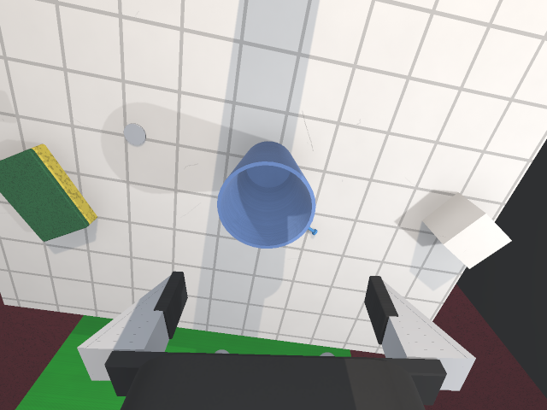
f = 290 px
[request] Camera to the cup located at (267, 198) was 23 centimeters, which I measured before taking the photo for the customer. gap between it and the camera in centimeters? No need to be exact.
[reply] 23
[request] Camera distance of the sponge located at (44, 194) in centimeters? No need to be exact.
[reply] 23
